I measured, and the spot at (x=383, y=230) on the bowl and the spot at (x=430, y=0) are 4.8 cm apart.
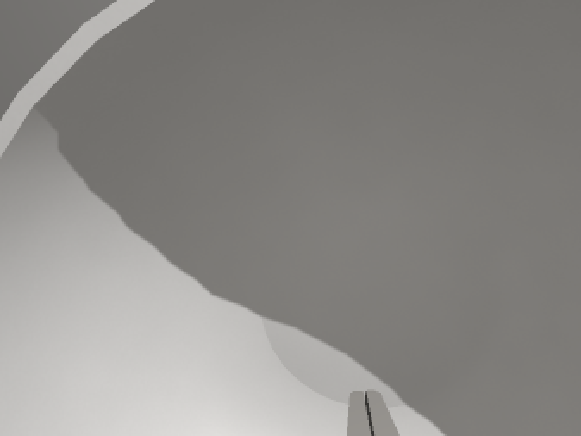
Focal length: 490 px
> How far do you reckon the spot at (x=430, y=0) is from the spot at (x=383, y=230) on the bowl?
4.8 cm
